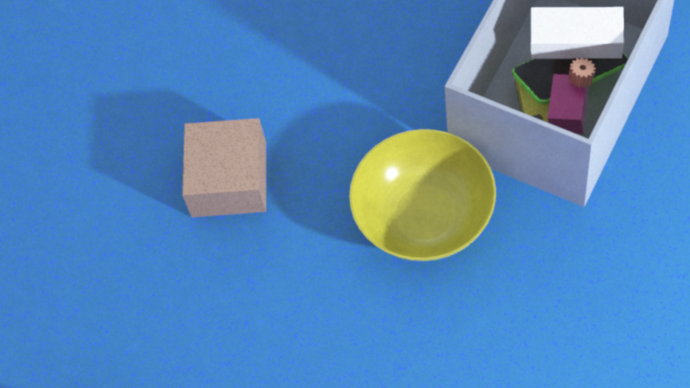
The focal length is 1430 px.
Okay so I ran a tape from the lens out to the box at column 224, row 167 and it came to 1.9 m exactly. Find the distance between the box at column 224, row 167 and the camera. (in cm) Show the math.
Distance: about 190.0 cm (your figure)
There's nothing to calculate: the depth is 190.0 cm.
